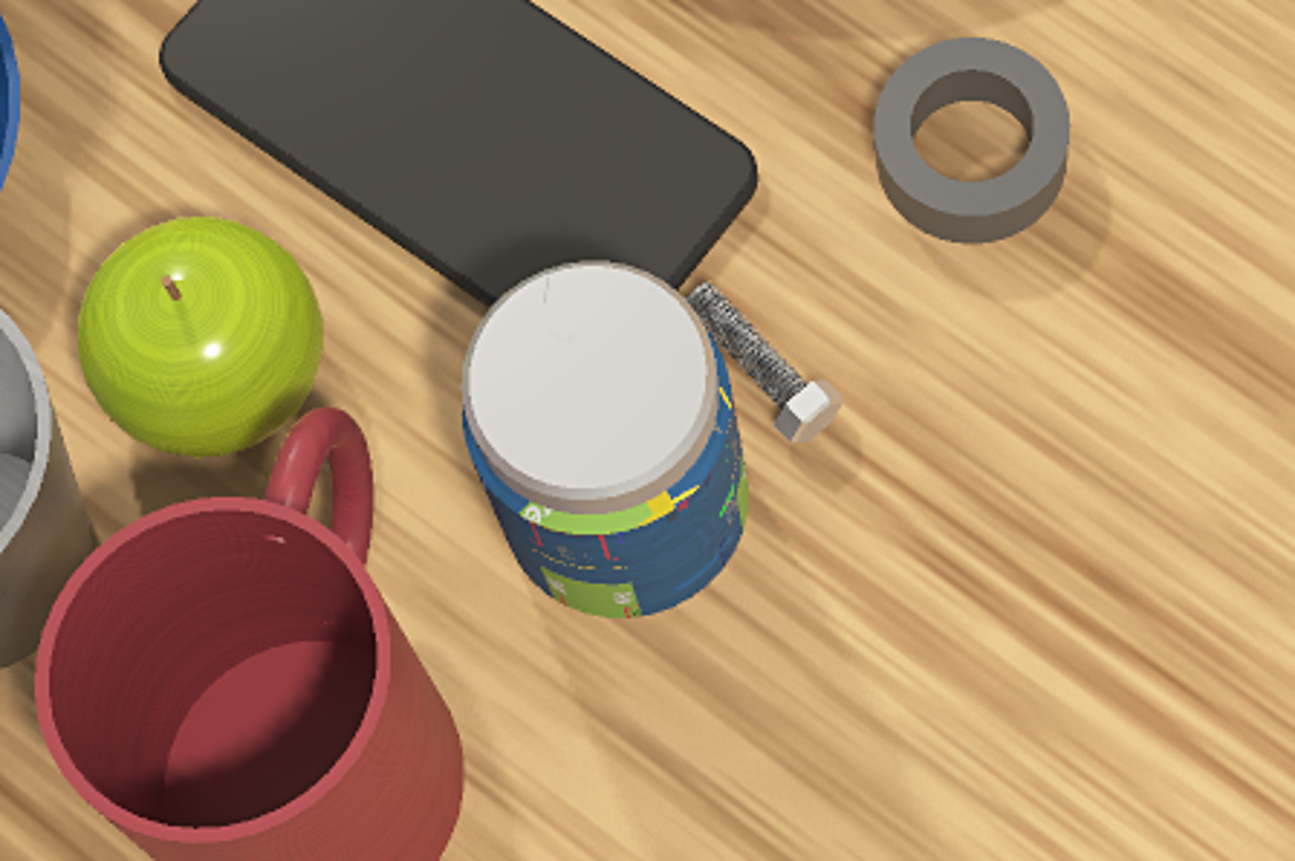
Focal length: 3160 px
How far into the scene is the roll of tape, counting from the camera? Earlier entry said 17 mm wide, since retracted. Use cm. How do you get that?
Real span ~ 4.9 cm
Edge pixels: (877, 141), (1068, 141)
Span in pixels = 1068 - 877 = 191 px
Distance from the camera = focal length * real span / span in pixels = 3160 * 4.9 / 191 = 81.1 cm
